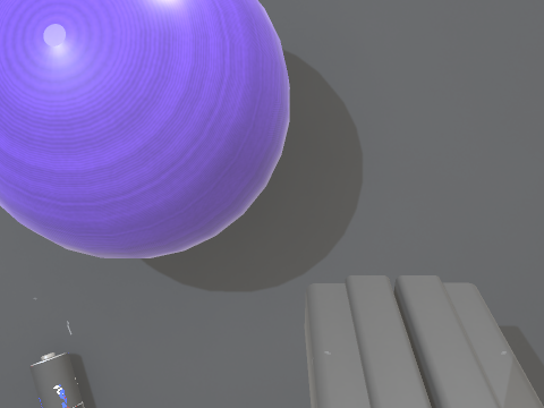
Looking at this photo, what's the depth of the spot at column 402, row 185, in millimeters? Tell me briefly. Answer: Close to 149 mm.
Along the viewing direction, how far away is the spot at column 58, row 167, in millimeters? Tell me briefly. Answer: 88 mm, roughly.
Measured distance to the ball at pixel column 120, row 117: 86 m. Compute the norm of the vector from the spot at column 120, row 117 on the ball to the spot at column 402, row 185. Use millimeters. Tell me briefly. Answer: Roughly 89 mm in a straight line.
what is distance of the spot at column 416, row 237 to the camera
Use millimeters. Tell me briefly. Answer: Its depth is about 147 mm.
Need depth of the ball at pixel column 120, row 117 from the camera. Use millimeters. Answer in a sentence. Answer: About 86 mm, going by the photo. Is 86 m a typo?
